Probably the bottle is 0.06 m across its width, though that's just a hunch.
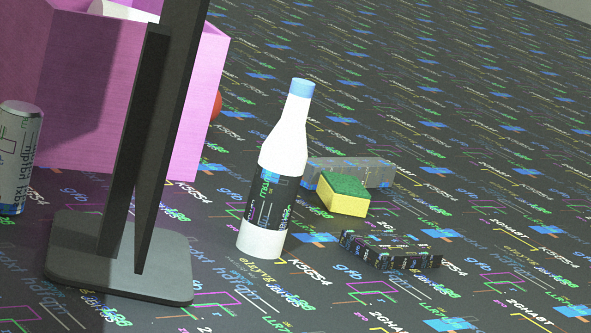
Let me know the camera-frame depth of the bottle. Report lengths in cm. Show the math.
Physical size ≈ 5.9 cm
Edge pixels: (257, 162), (302, 174)
Size in the image = sqrt((302 - 257)^2 + (174 - 162)^2) = 47 px
Focal length ≈ 1290 px
Depth = focal length * physical size / size in the image = 1290 * 5.9 / 47 = 161.9 cm
